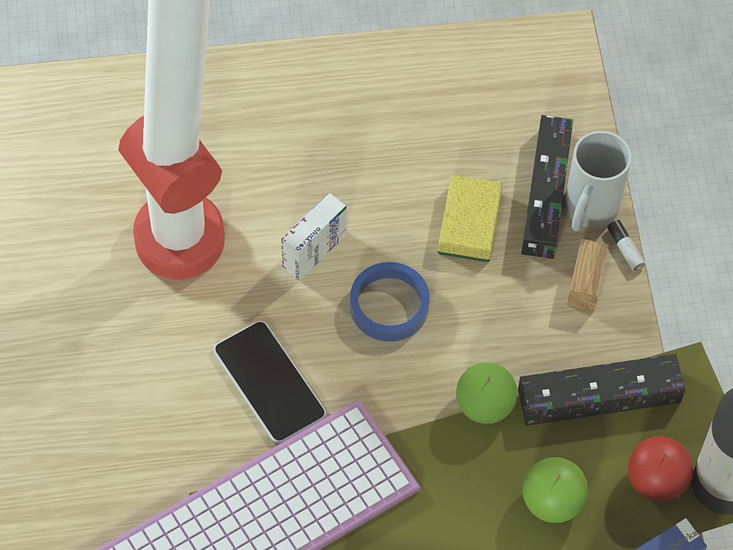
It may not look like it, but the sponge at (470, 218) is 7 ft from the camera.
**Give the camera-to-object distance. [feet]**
7

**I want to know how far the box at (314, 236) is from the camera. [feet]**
7

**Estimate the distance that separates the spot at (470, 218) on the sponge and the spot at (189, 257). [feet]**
1

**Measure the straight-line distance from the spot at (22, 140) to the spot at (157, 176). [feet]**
1

